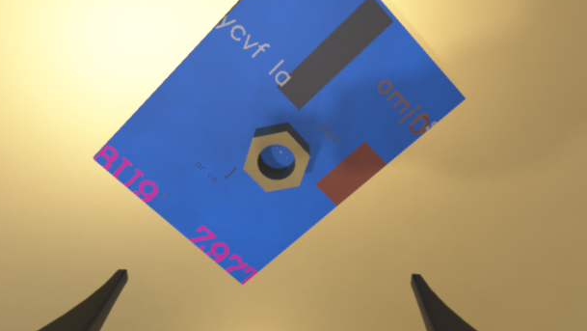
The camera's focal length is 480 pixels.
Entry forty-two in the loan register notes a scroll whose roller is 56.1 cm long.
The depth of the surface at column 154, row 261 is 31.7 cm.
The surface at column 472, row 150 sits 28.2 cm from the camera.
